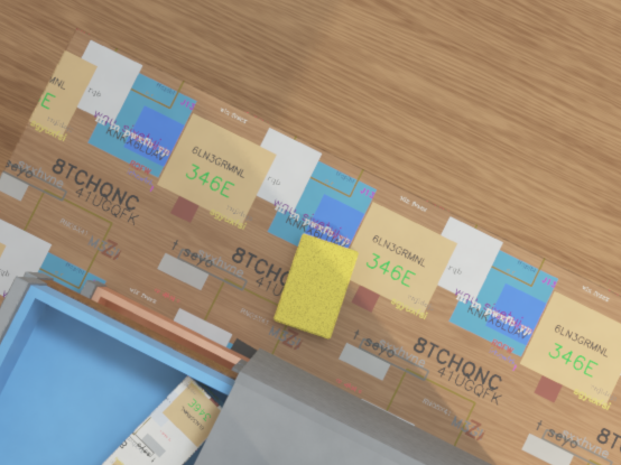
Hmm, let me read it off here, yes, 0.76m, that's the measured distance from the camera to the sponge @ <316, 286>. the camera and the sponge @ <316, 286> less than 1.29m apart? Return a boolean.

True

